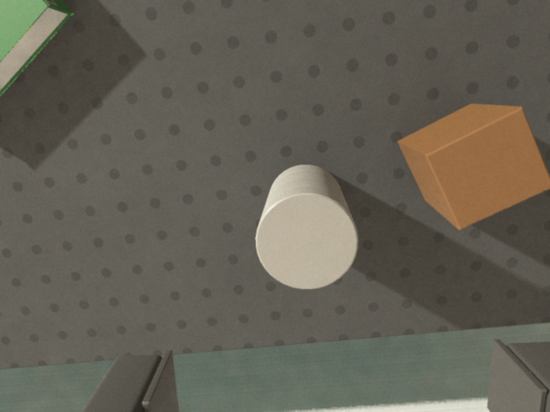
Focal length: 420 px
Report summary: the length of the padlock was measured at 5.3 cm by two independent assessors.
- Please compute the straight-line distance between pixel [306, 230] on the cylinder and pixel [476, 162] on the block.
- about 9.6 cm
